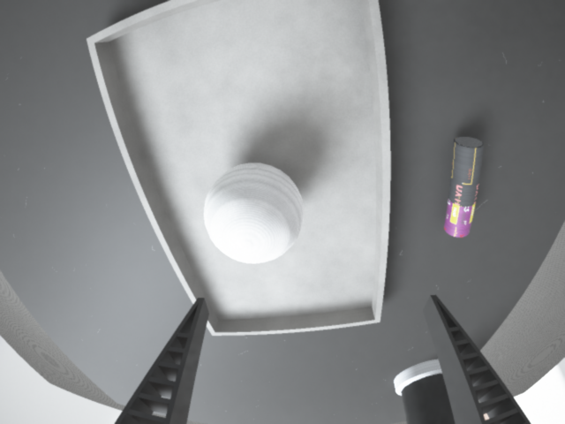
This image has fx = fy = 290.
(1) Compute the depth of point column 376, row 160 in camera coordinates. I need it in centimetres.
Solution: 16.9 centimetres
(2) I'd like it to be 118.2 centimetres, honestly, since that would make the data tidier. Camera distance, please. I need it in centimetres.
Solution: 16.9 centimetres
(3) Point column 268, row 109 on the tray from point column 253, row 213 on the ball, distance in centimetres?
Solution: 6.5 centimetres
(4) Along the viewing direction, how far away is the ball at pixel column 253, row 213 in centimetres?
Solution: 13.4 centimetres
